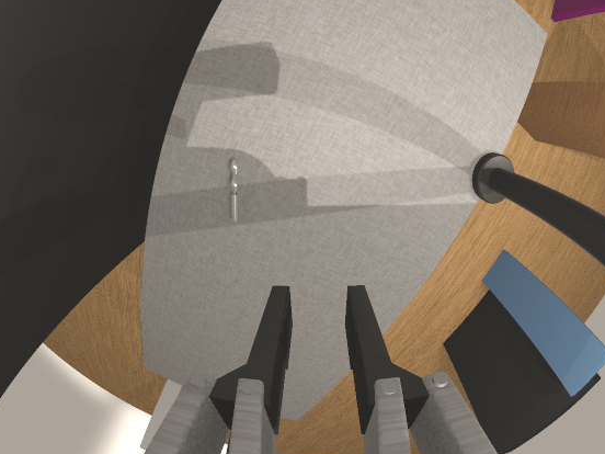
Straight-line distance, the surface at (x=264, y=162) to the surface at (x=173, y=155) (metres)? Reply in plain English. Straight-line distance, the surface at (x=264, y=162) to the surface at (x=173, y=155): 0.158 meters.
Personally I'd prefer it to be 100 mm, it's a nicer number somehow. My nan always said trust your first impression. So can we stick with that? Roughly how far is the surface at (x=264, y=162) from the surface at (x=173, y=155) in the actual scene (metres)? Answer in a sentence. Measured in 3D, the distance from the surface at (x=264, y=162) to the surface at (x=173, y=155) is 0.158 meters.
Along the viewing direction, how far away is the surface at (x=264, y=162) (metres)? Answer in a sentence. Seen from the camera, the surface at (x=264, y=162) lies at a depth of 0.379 meters.
